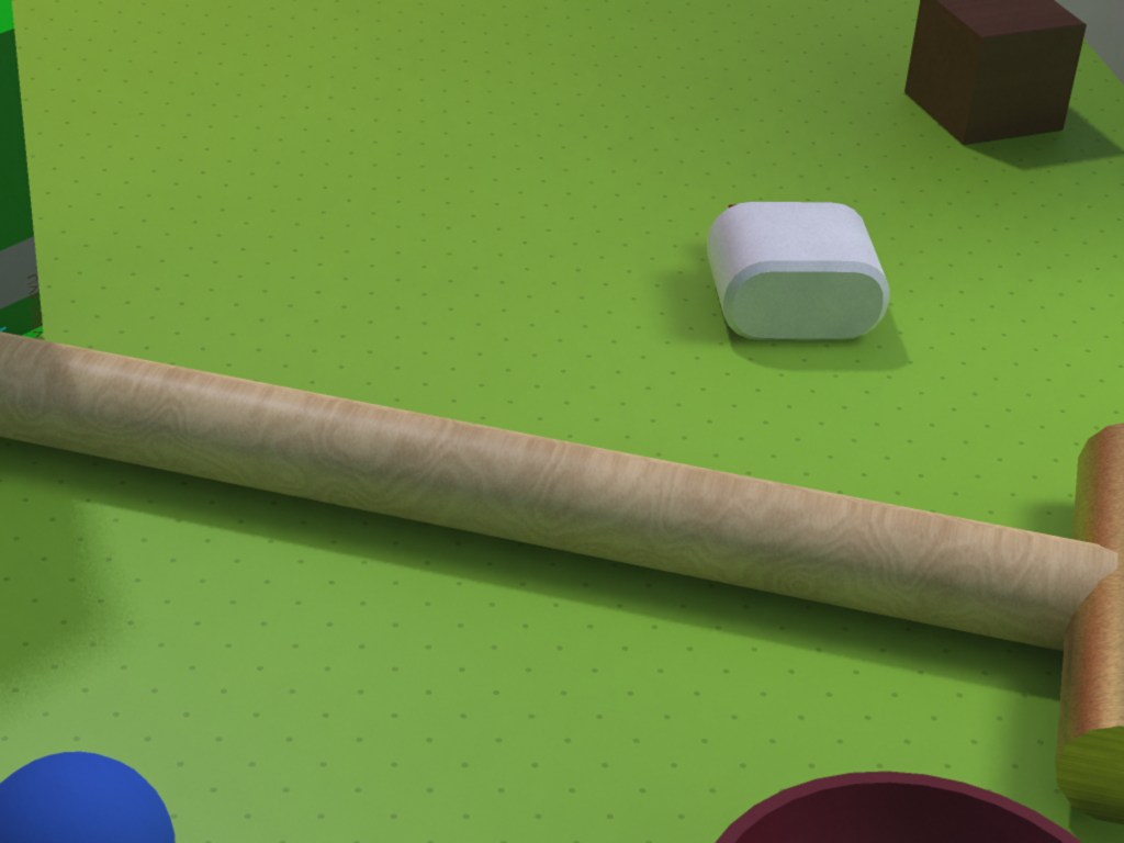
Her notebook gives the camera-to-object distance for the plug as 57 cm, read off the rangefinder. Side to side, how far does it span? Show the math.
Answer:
Distance from the camera ≈ 57.0 cm (given)
Opposite edges: (711, 271), (881, 271)
Apparent size = 881 − 711 = 170 px
Focal length ≈ 2130 px
Physical size = distance from the camera × apparent size ÷ focal length = 57.0 × 170 ÷ 2130 = 4.5 cm
